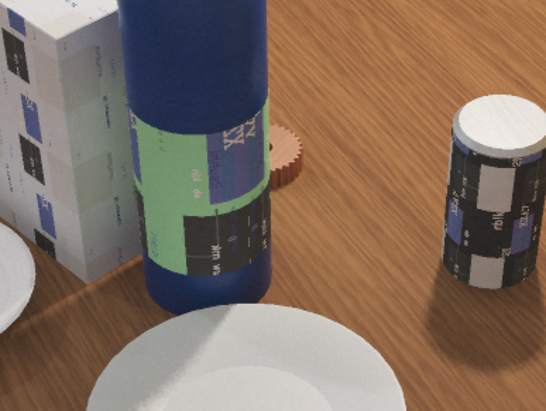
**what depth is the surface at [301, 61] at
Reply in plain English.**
The surface at [301, 61] has a depth from the camera of 1.242 m.

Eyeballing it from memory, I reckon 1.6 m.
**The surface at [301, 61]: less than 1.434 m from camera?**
Yep

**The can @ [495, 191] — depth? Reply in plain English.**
The distance between the lens and the can @ [495, 191] is 0.97 m.

